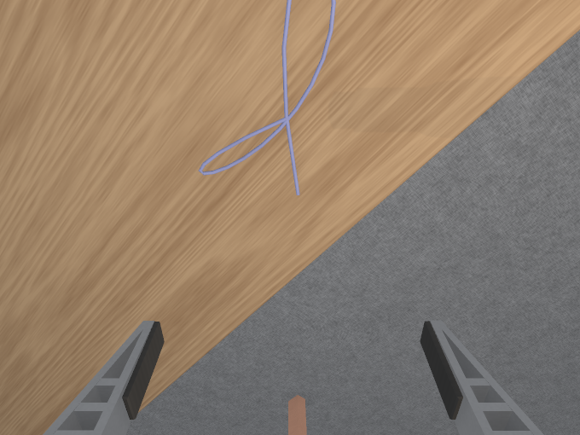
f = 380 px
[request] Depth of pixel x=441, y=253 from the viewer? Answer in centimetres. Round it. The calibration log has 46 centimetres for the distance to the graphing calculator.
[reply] 147 centimetres
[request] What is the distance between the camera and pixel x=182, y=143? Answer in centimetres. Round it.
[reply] 41 centimetres
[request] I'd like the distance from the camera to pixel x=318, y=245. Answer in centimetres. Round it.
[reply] 47 centimetres
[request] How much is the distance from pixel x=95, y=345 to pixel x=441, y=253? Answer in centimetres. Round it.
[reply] 126 centimetres
